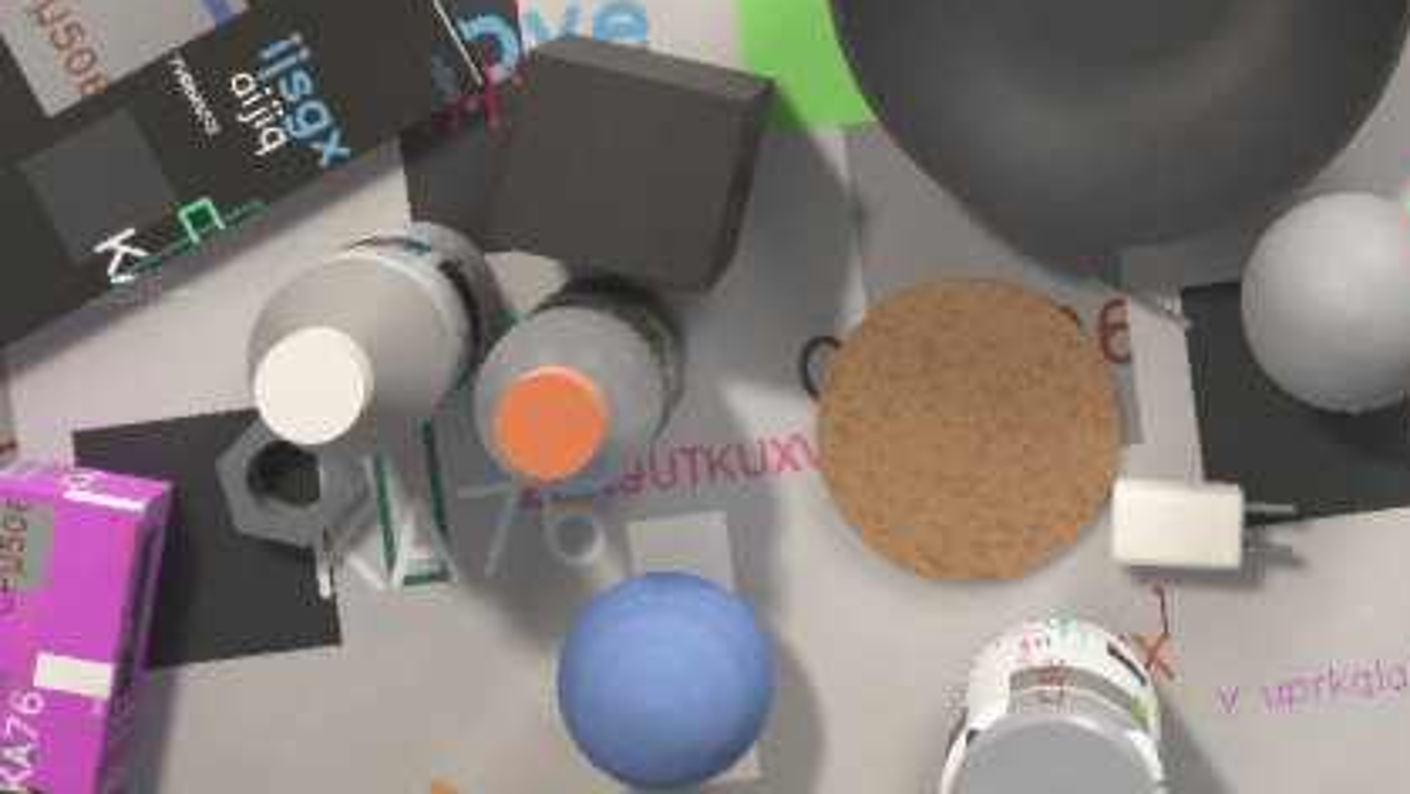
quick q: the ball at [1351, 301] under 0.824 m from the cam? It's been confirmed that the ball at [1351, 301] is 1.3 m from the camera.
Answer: no
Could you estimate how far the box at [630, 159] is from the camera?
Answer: It's 1.277 m away.
